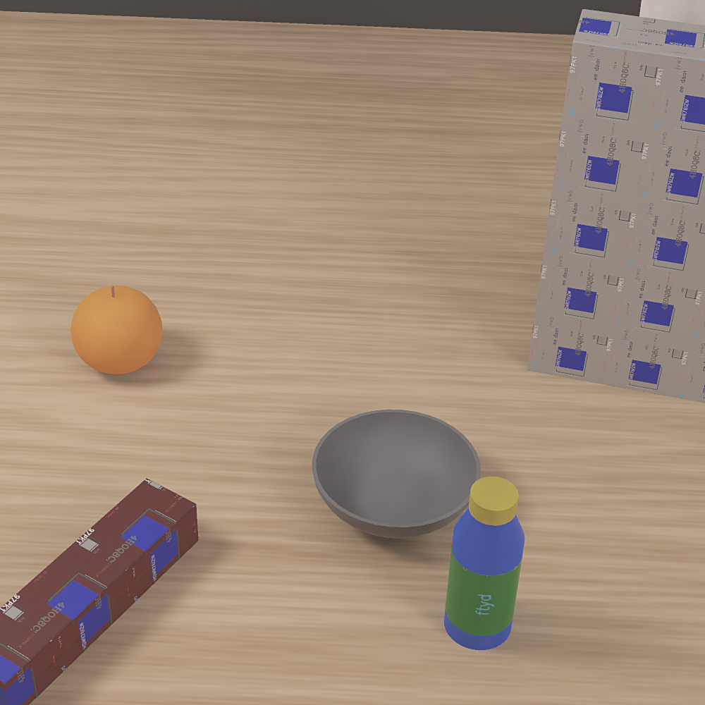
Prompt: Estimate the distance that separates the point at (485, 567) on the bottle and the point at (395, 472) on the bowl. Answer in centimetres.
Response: 18.7

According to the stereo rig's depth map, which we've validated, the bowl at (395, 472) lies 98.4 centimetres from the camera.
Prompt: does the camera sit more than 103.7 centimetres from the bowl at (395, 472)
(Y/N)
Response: N

